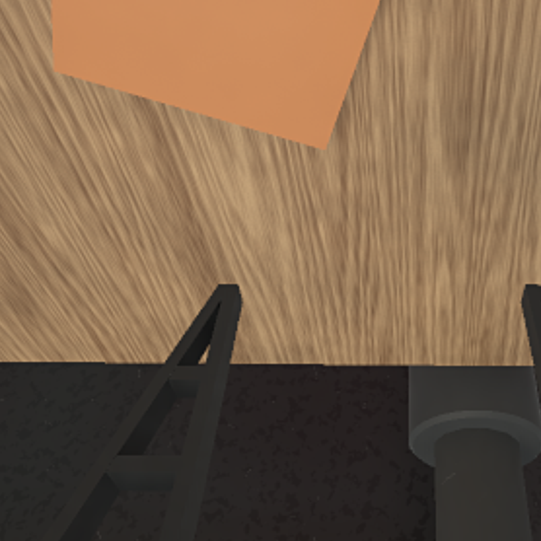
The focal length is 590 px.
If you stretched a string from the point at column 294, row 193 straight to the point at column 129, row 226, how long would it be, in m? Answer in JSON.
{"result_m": 0.089}
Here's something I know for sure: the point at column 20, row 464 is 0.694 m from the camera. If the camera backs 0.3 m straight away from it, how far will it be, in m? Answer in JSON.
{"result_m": 0.994}
